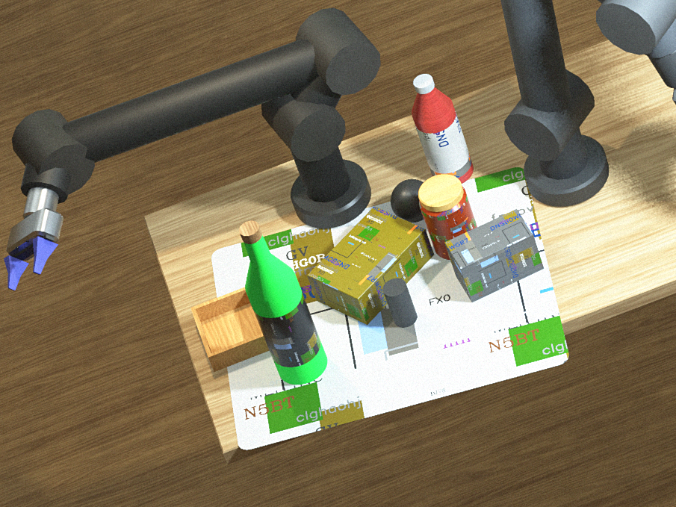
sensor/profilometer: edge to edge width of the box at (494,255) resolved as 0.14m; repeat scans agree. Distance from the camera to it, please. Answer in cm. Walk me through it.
Physical span ~ 14.0 cm (given)
Edge pixels: (455, 274), (533, 237)
Apparent span = sqrt((533 - 455)**2 + (274 - 237)**2) = 86 px
Focal length ~ 3720 px
Distance from the camera = focal length * physical span / apparent span = 3720 * 14.0 / 86 = 605.6 cm
